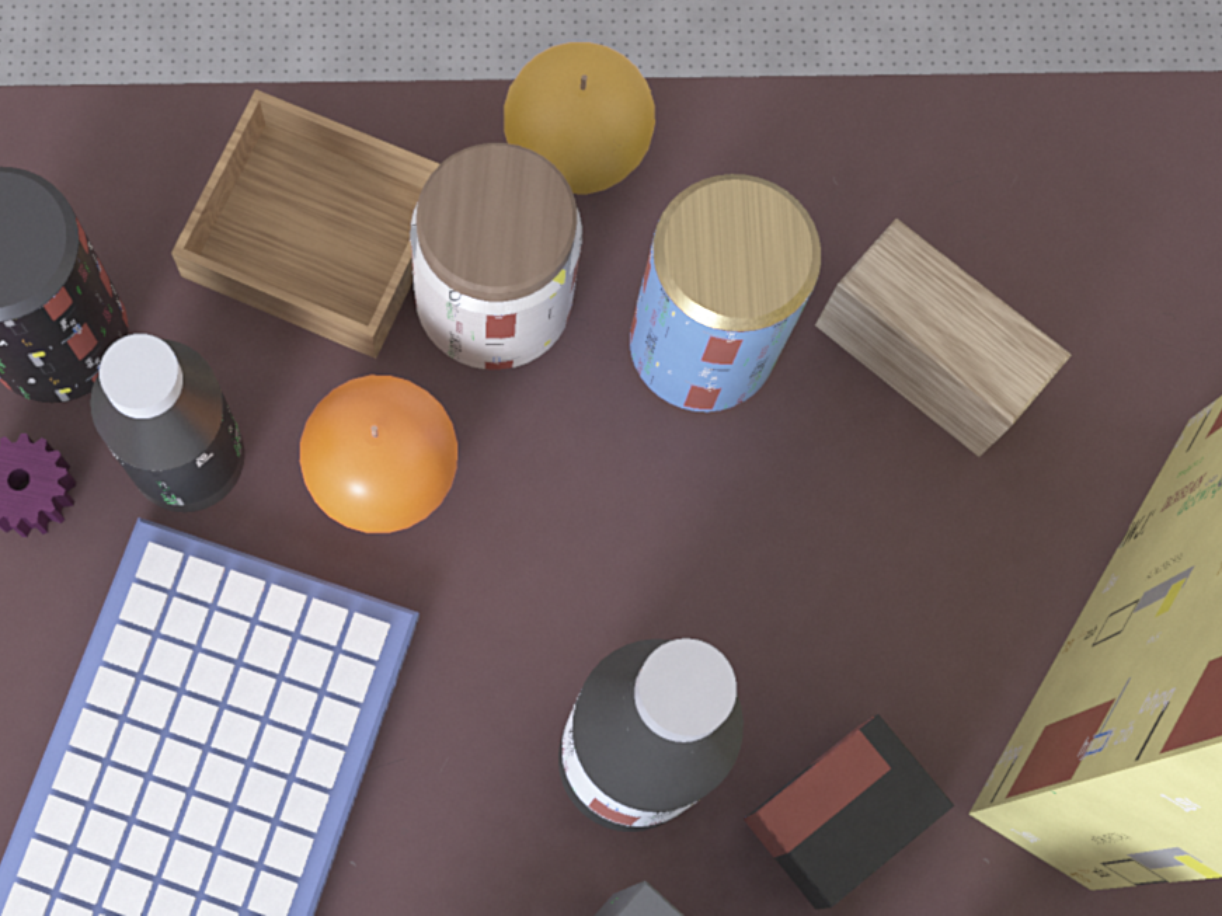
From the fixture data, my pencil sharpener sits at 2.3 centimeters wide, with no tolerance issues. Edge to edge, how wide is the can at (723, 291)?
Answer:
6 centimeters
